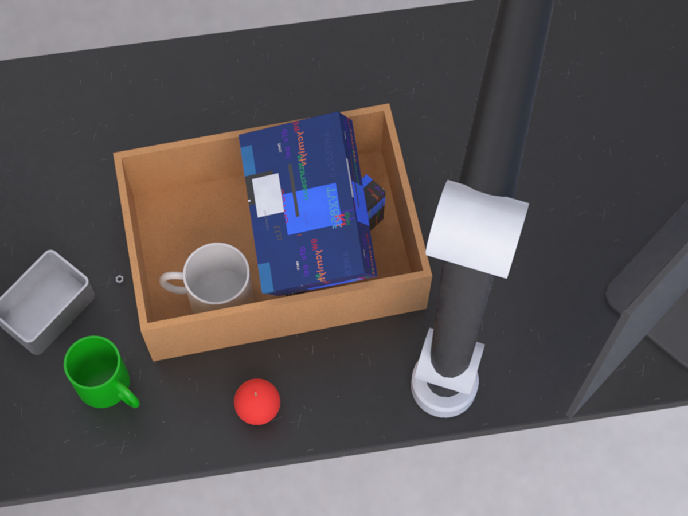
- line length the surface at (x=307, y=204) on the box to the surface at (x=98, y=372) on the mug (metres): 0.4
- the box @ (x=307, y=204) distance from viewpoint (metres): 1.7
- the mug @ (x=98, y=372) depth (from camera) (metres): 1.8
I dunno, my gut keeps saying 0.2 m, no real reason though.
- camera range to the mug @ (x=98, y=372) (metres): 1.8
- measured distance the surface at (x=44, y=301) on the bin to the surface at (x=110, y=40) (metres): 1.1
